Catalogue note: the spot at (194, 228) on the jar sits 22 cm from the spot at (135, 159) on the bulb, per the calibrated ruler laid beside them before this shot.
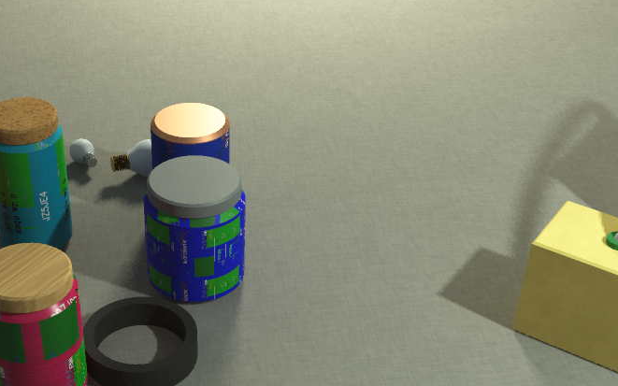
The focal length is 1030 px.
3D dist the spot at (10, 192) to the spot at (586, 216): 48.8 cm
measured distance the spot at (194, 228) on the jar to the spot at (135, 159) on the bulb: 22 cm
